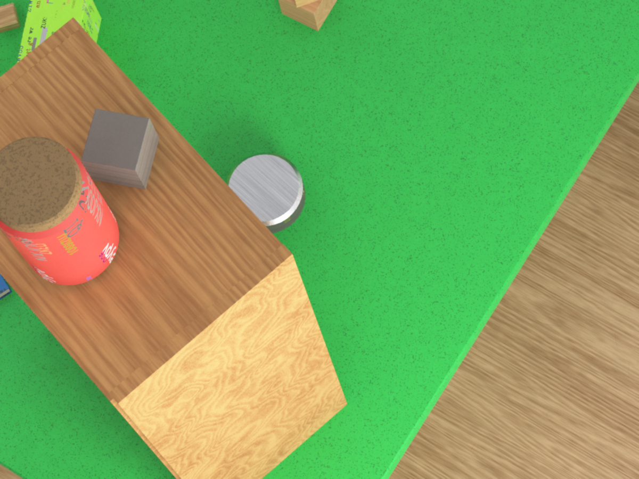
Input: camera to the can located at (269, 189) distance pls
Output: Depth: 2.14 m.
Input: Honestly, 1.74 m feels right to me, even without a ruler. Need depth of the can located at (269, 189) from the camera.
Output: The can located at (269, 189) sits about 2.14 m away.
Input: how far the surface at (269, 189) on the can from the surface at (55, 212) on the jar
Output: About 0.69 m apart.
